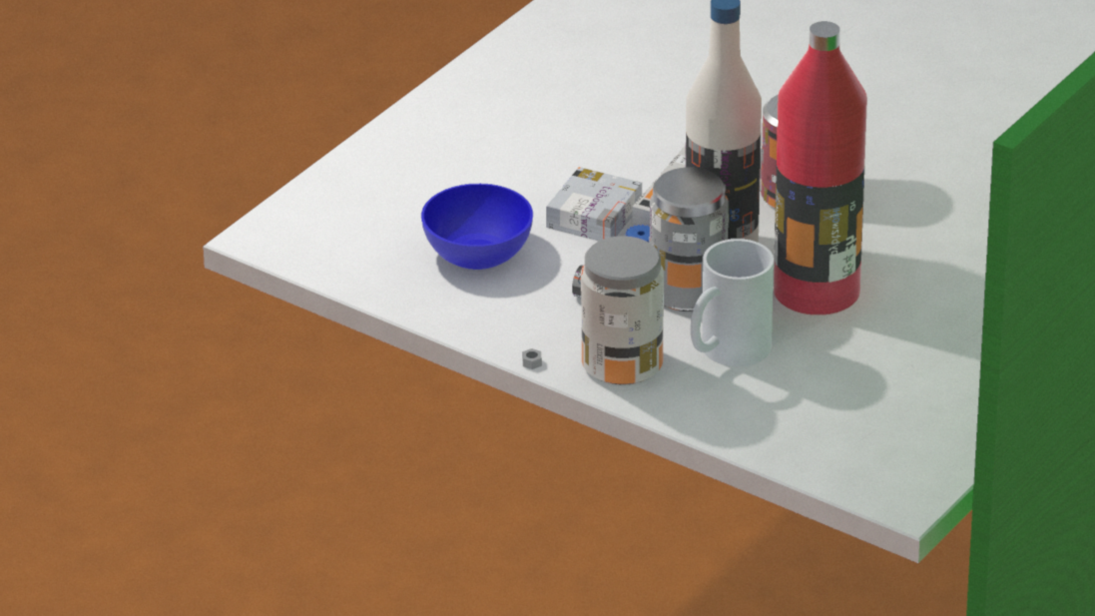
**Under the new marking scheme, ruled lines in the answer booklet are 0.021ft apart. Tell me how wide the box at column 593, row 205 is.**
Looks like 0.3ft.

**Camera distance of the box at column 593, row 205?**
Estimated at 15.2ft.

